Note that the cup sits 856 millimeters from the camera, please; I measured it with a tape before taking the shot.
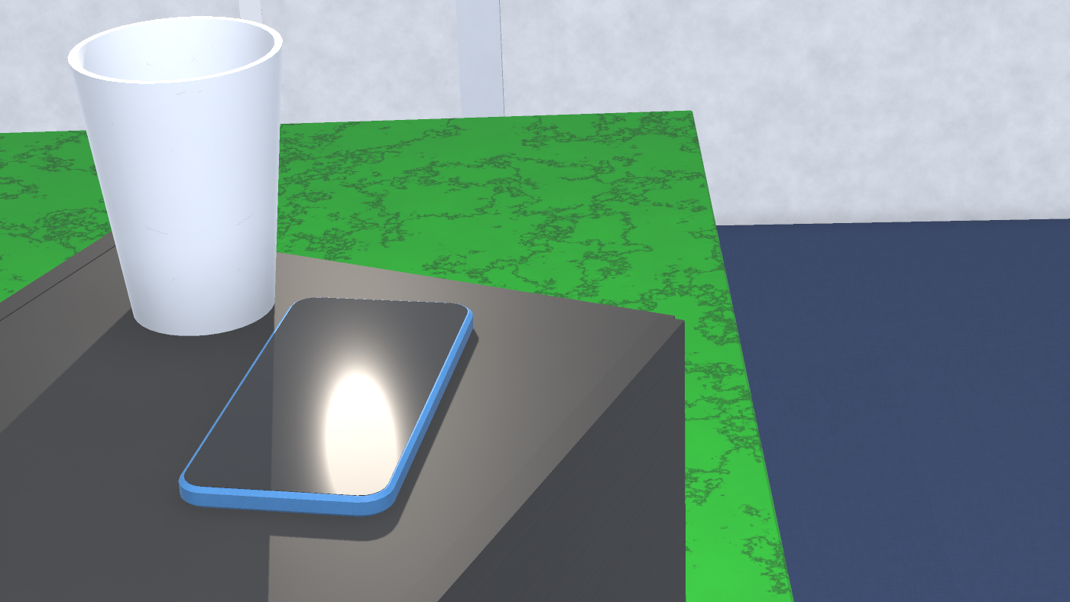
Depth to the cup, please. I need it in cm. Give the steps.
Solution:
Distance from the camera = 85.6 cm (from the question)
There's nothing to calculate: the depth is 85.6 cm.
